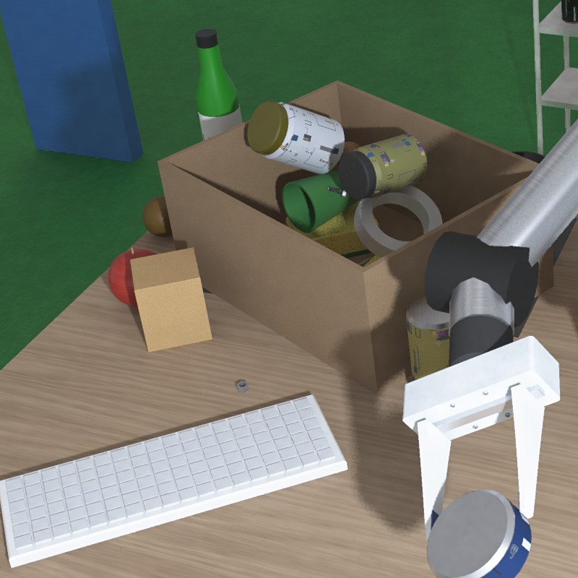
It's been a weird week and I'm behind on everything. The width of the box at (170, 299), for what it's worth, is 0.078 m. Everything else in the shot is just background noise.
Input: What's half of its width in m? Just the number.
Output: 0.039
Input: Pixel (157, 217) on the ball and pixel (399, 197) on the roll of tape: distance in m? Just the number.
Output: 0.353
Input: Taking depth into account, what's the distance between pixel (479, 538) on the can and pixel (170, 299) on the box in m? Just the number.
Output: 0.682
